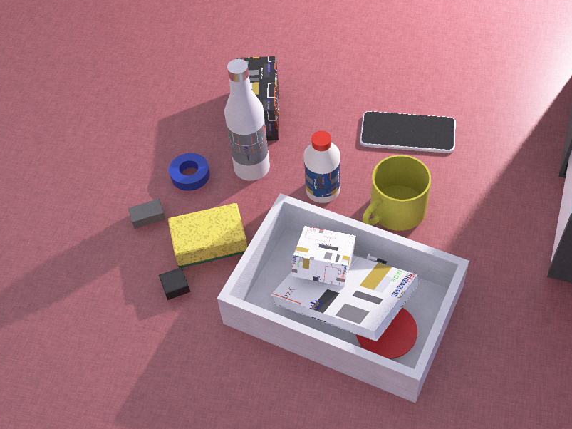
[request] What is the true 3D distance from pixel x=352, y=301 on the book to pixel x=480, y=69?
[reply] roughly 22.7 in
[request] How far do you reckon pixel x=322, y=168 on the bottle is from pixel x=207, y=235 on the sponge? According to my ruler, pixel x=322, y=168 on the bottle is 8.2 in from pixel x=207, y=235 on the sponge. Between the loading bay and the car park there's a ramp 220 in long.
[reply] 8.2 in, going by the figure you gave.
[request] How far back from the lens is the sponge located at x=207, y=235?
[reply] Depth: 50.2 in.
